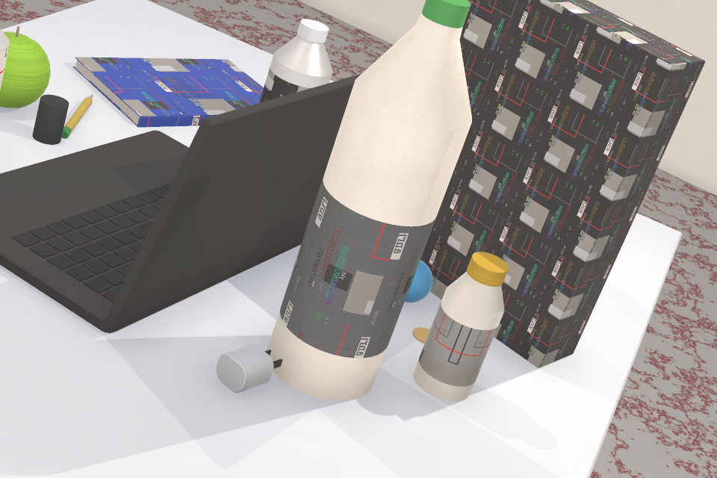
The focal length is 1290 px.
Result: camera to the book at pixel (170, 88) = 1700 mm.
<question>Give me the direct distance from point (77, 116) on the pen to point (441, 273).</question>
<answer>479 mm</answer>
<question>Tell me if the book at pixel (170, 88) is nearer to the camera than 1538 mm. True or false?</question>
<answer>false</answer>
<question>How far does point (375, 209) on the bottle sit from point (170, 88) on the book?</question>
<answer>668 mm</answer>
